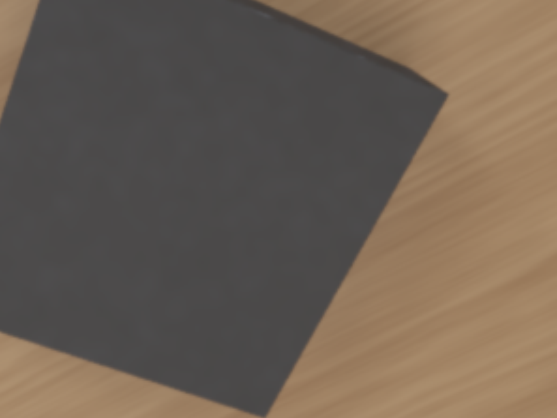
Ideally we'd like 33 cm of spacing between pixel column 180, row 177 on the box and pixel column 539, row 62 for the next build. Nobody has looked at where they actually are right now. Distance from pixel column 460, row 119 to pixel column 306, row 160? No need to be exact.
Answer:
approximately 9 cm
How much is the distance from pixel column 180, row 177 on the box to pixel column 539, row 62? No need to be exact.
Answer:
approximately 16 cm
